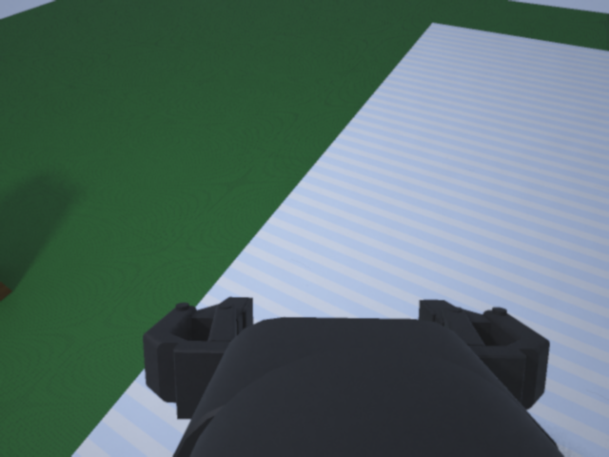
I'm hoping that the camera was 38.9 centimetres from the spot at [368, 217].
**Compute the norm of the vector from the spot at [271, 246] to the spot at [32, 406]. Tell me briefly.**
Around 120.8 centimetres, point to point.

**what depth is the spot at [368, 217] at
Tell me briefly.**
Maybe 47 centimetres.

